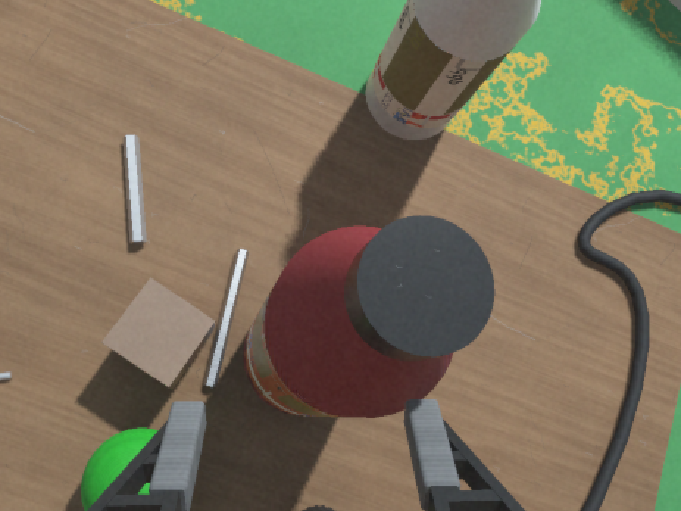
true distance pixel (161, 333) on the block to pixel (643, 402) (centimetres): 24
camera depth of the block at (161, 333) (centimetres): 26
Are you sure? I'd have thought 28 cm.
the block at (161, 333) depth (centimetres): 26
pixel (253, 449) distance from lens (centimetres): 29
